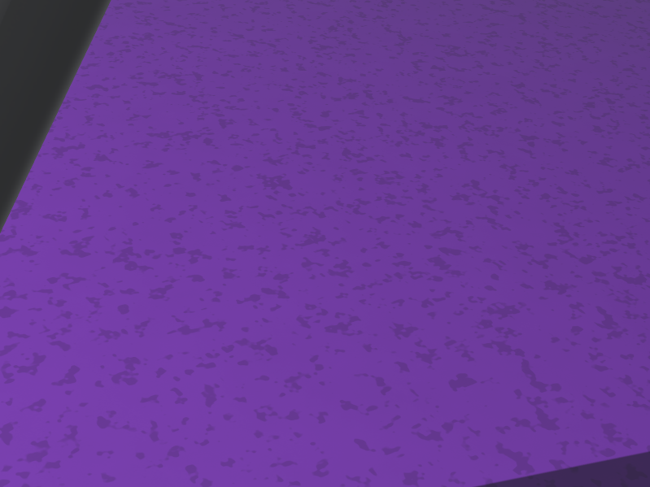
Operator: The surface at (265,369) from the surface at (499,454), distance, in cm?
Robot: roughly 12.7 cm
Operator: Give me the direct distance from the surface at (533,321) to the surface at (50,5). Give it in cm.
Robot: roughly 40.6 cm
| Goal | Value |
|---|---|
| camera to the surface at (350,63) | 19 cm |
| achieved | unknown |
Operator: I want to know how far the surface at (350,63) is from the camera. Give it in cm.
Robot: roughly 92.8 cm
